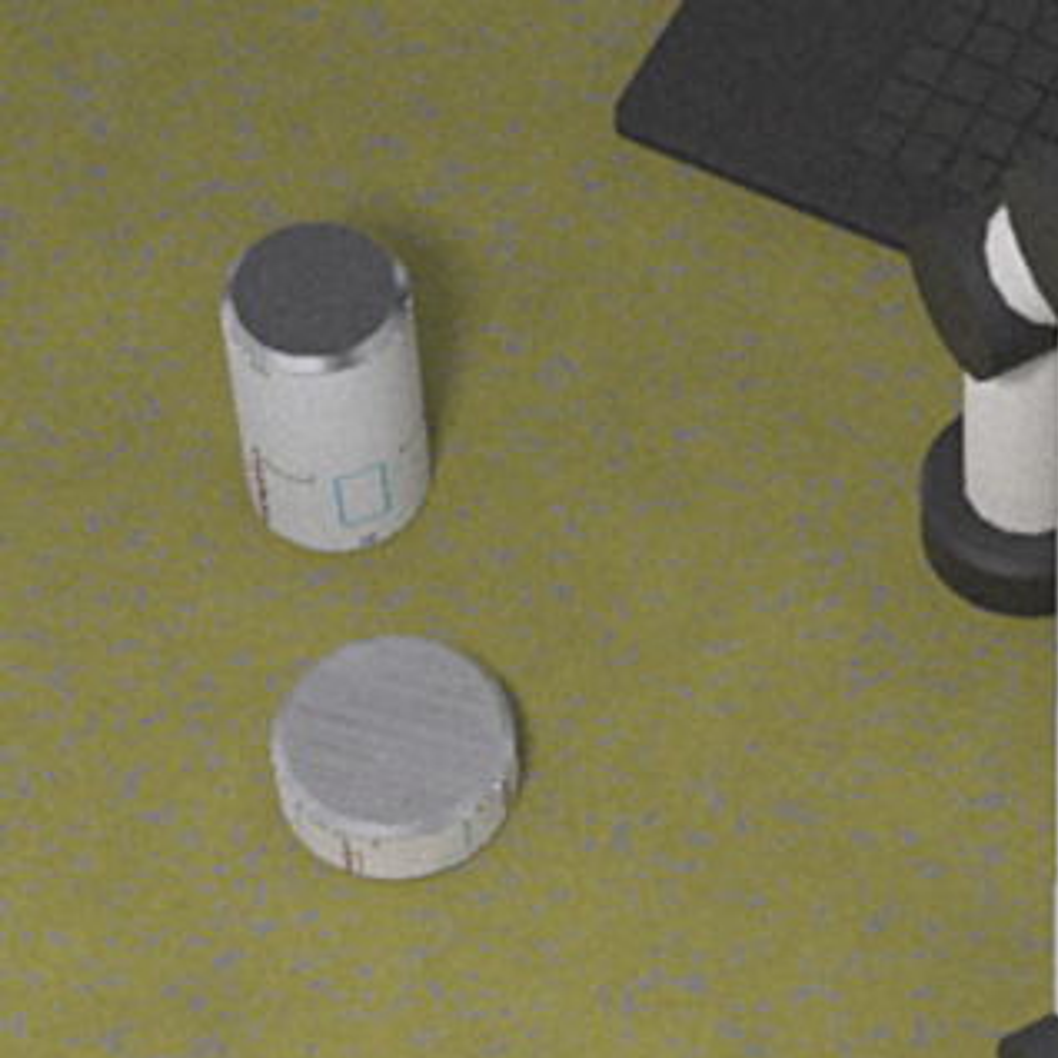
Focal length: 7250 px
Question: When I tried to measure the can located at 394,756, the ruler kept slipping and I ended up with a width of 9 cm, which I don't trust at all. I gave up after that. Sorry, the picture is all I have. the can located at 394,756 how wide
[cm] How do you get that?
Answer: Depth ≈ 254.3 cm
Endpoints: (274, 756), (514, 756)
Apparent span = 514 - 274 = 240 px
True span = depth × apparent span / focal length = 254.3 × 240 / 7250 = 8.4 cm
